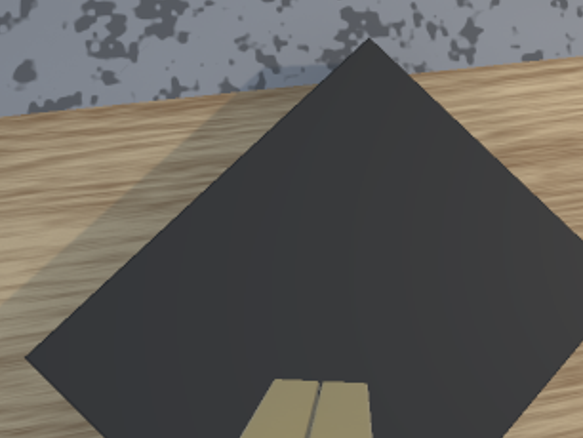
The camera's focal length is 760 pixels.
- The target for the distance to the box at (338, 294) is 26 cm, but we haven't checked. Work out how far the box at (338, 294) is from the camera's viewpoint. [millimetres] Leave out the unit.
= 227
